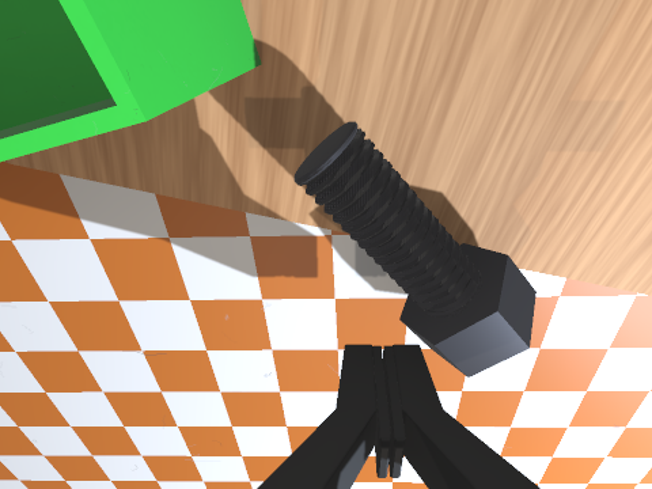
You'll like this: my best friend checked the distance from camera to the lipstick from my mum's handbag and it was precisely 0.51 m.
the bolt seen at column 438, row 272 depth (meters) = 0.09
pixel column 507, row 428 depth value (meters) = 0.16
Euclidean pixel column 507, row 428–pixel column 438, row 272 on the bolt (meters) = 0.12
